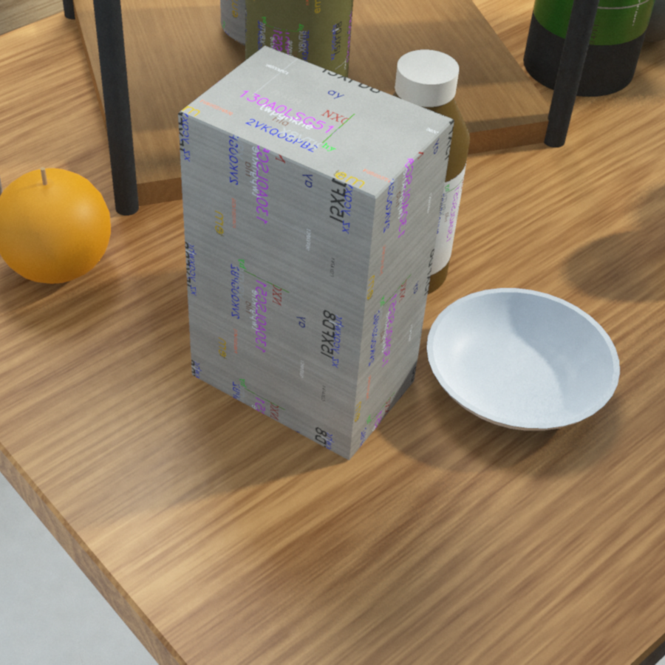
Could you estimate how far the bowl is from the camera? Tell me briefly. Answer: About 609mm from the camera.
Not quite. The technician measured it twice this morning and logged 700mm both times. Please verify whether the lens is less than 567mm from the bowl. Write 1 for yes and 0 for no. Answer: 0
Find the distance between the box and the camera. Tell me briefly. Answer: 558mm from the camera.
